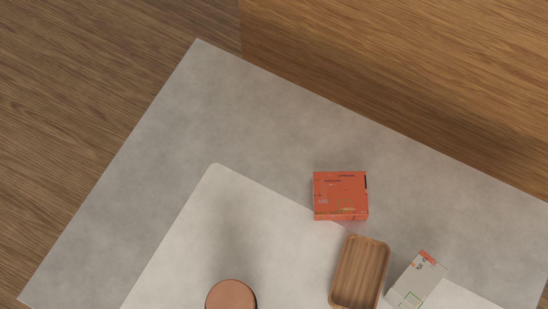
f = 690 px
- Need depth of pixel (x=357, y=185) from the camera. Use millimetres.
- 1105 millimetres
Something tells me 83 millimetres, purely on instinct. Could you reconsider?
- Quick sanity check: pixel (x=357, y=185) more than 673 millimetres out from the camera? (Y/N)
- Y
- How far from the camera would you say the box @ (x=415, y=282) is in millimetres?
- 996 millimetres
